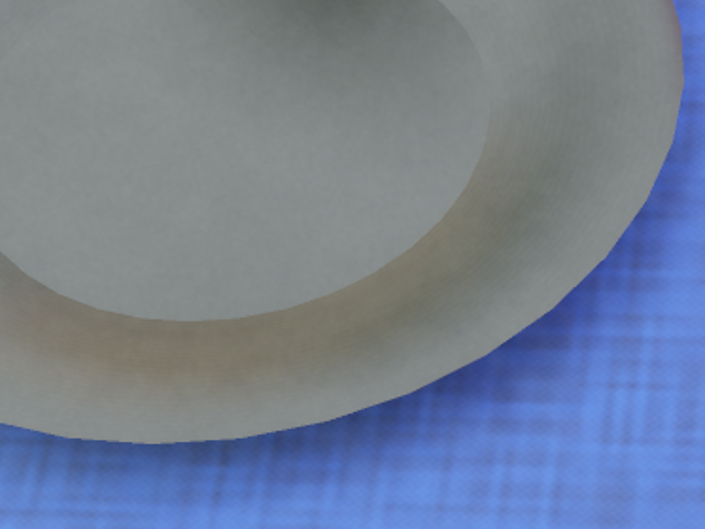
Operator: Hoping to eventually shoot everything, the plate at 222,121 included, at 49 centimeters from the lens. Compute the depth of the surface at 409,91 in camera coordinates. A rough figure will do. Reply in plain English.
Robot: In camera coordinates, the surface at 409,91 has a depth of 107 centimeters.
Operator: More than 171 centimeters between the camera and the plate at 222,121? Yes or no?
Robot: No.
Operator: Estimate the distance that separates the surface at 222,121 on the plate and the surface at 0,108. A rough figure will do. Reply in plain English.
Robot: The distance from the surface at 222,121 on the plate to the surface at 0,108 is 7 centimeters.
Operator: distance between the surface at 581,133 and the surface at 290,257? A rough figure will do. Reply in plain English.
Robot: Between the surface at 581,133 and the surface at 290,257, the distance is 9 centimeters.
